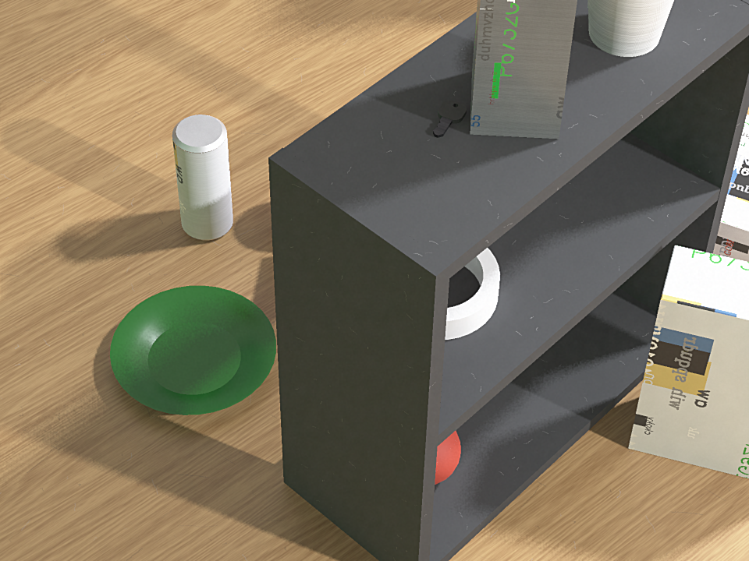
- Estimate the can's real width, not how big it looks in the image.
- It measures about 0.05 m.
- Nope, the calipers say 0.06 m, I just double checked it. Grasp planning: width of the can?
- 0.06 m
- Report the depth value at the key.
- 1.47 m.
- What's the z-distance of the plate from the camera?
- The depth is 1.92 m.
